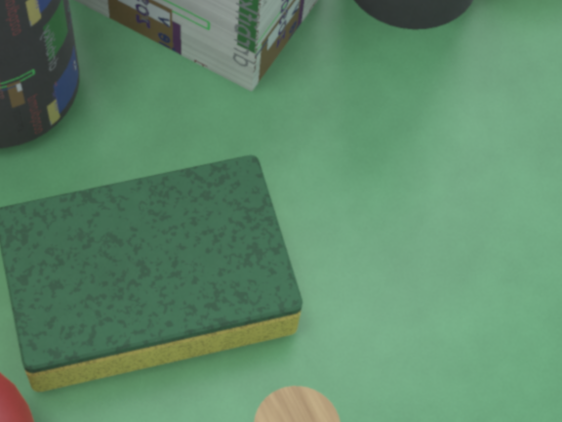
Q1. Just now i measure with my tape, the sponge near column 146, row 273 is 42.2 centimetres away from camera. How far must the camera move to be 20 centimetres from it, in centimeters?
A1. That comes to 22.2 centimetres.

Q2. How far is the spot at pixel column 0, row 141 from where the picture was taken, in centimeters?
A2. The camera is 46.2 centimetres from the spot at pixel column 0, row 141.

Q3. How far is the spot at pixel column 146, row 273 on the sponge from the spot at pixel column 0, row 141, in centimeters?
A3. Straight line: 9.1 centimetres.

